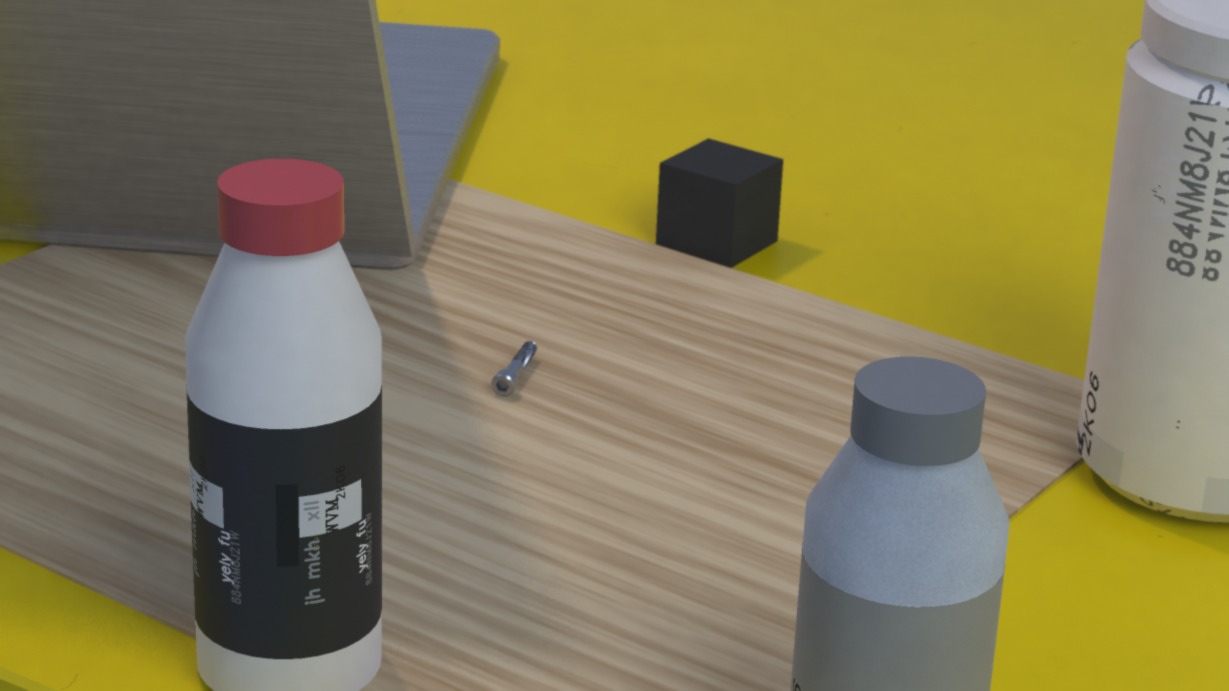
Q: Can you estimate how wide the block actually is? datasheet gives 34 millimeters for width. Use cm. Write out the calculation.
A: True size = 3.4 cm (your figure)
No estimate is needed, so the answer is 3.4 cm.
